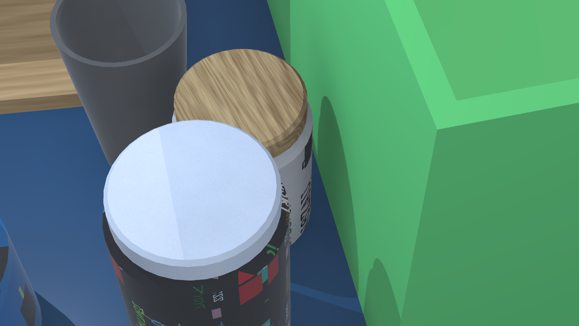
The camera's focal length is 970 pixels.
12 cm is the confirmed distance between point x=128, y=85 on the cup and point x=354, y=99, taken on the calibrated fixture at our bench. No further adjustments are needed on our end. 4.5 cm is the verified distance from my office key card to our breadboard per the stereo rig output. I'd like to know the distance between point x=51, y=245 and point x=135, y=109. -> 9.6 cm
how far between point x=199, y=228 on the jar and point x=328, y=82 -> 13.3 cm
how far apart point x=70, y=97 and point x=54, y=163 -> 4.3 cm
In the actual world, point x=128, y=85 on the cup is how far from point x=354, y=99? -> 12 cm
